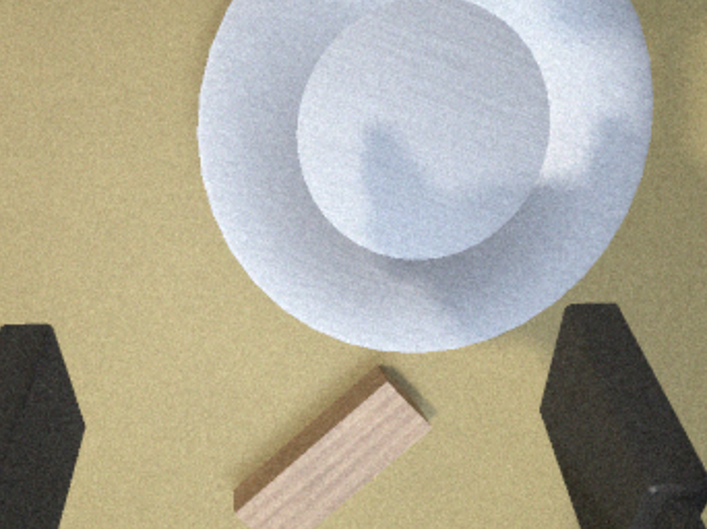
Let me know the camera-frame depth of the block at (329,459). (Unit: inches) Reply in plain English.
About 16.3 inches.

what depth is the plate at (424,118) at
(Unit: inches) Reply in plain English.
It's roughly 15.6 inches from the lens.

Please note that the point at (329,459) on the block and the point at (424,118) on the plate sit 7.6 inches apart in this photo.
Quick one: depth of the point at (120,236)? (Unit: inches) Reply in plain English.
15.3 inches from the camera.

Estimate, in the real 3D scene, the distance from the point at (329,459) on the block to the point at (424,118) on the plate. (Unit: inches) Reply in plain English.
7.6 inches

